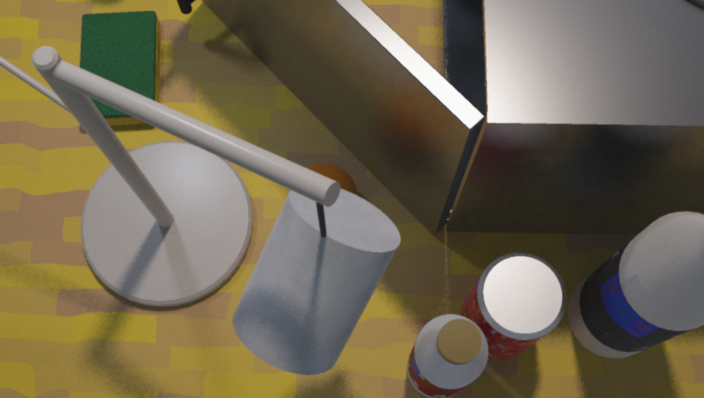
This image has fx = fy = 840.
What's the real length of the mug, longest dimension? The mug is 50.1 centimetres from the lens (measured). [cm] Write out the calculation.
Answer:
Depth ≈ 50.1 cm, as given
Opposite edges: (270, 365), (355, 195)
Apparent size = √((355 - 270)² + (365 - 195)²) = 190 px
True size = depth · apparent size / focal length = 50.1 · 190 / 840 = 11.3 cm
